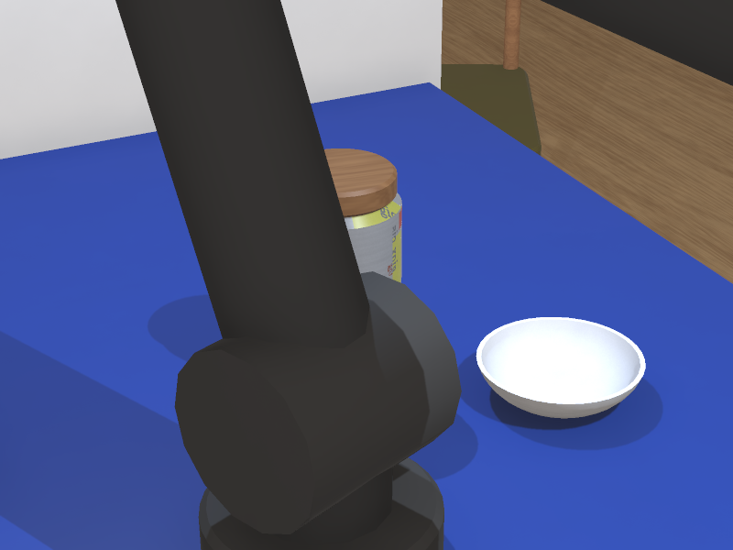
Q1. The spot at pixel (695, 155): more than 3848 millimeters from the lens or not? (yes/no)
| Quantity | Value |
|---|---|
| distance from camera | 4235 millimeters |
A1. yes

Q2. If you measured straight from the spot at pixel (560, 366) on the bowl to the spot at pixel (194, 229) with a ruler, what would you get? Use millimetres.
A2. It comes to 390 millimeters.

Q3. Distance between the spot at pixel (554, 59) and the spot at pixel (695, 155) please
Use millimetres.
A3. 886 millimeters

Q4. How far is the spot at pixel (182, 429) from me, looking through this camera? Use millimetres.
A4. 861 millimeters.

